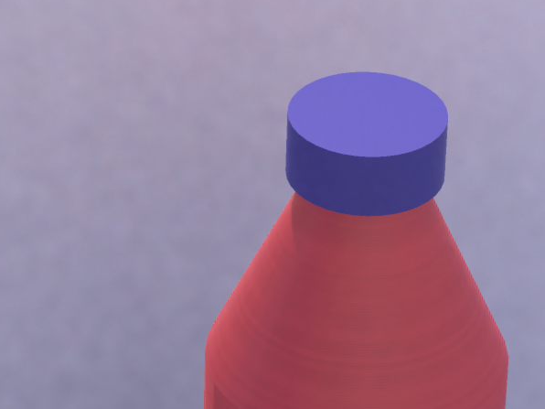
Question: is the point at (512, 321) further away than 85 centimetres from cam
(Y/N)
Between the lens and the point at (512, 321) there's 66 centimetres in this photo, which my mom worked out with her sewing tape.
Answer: N.

